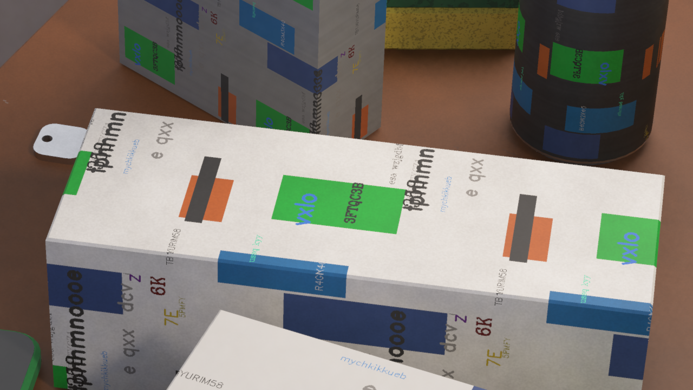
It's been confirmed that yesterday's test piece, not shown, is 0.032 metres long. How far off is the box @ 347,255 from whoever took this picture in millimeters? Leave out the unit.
812
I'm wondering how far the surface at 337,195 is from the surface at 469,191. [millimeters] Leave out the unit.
43
